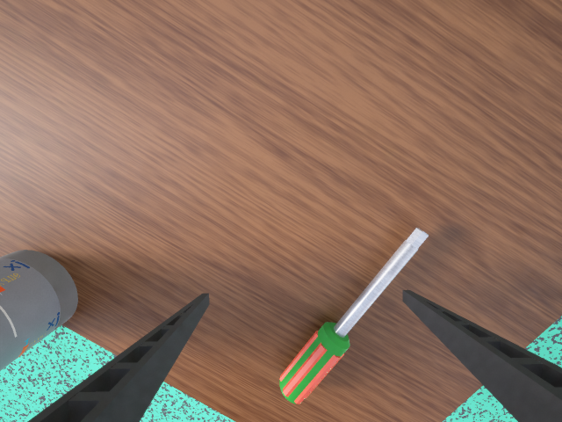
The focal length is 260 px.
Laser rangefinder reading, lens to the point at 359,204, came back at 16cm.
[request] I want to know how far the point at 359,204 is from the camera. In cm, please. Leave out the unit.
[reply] 16
